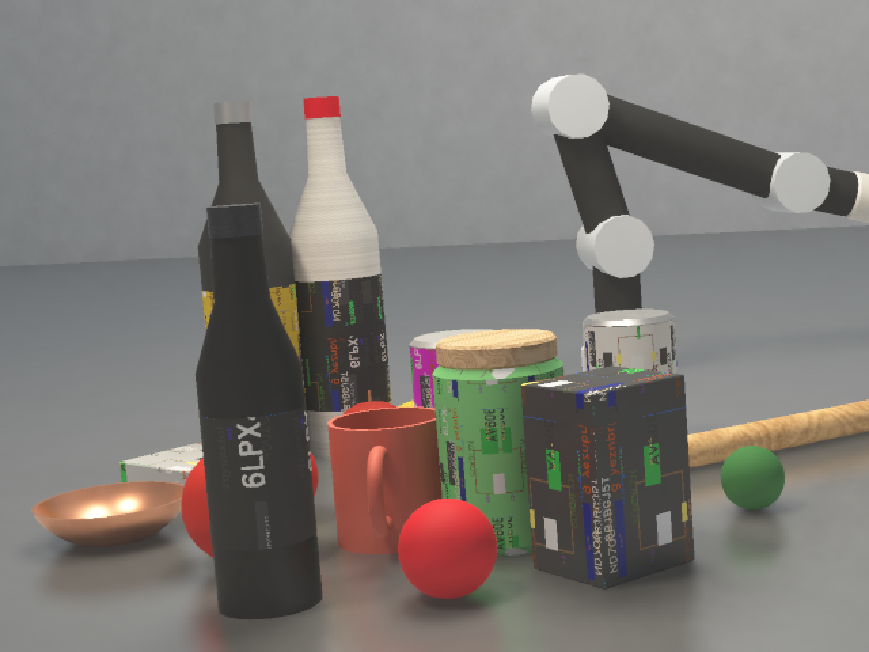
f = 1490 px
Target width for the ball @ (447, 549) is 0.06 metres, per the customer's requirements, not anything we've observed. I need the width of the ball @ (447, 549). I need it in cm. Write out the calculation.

Depth ~ 83.7 cm
Opposite edges: (398, 548), (496, 548)
Size in pixels = 496 - 398 = 98 px
Actual size = depth * size in pixels / focal length = 83.7 * 98 / 1490 = 5.5 cm
